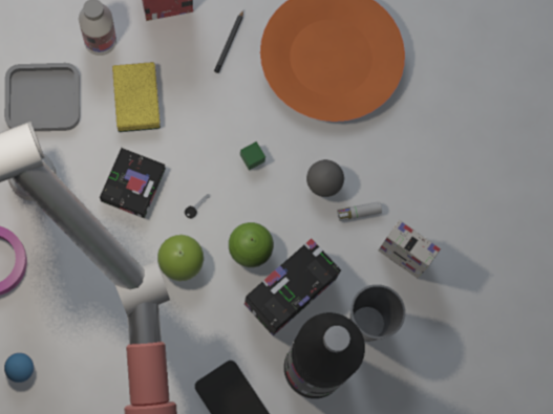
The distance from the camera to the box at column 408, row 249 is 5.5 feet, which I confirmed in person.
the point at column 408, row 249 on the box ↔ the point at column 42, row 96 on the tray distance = 2 feet.
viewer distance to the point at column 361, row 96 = 6 feet.
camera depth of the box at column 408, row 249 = 5.5 feet.
